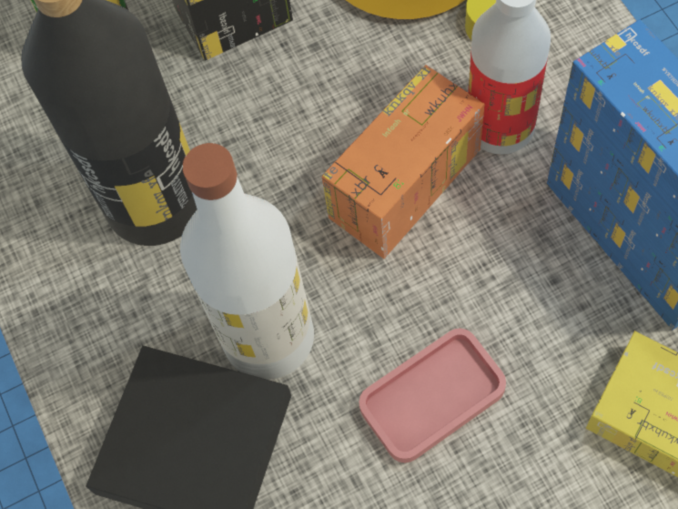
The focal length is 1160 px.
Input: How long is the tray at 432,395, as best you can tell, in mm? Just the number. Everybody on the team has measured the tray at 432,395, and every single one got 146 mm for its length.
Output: 146
